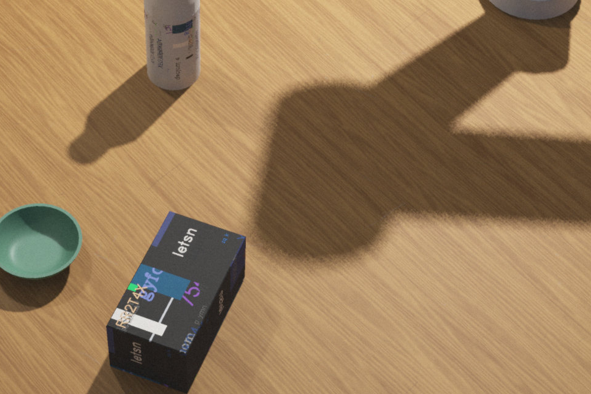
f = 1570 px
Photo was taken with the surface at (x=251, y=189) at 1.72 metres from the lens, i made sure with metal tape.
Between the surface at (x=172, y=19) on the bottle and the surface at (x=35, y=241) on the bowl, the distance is 0.28 metres.
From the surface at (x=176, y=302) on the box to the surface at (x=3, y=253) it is 0.22 metres.
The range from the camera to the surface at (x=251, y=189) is 1.72 metres.
